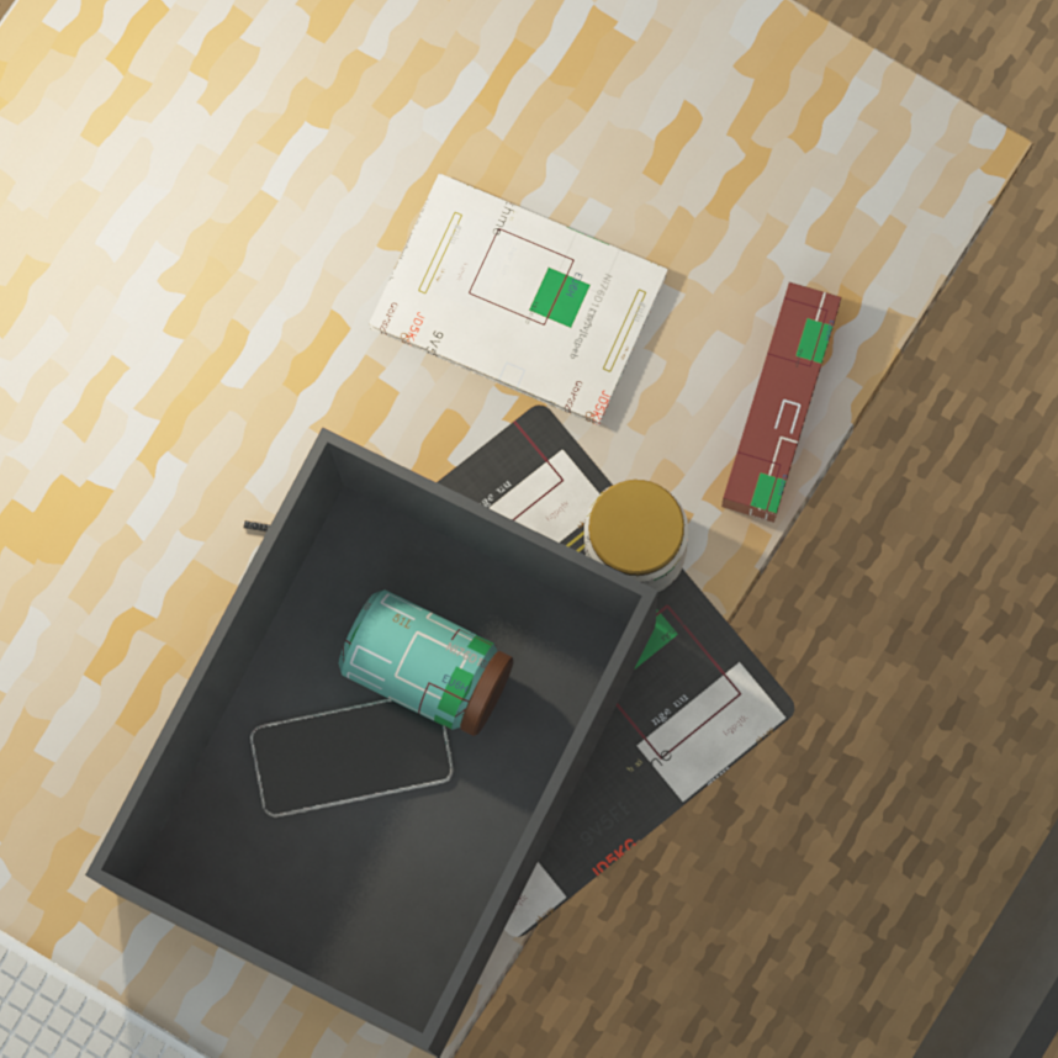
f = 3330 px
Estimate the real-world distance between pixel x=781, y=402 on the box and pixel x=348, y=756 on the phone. roughly 0.47 meters
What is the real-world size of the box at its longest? roughly 0.2 meters
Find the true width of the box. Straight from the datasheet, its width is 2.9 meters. That 2.9 meters doesn't fit this picture. I'd estimate 0.05 meters.
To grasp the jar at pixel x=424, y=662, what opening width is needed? roughly 0.08 meters
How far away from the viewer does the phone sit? roughly 2.77 meters
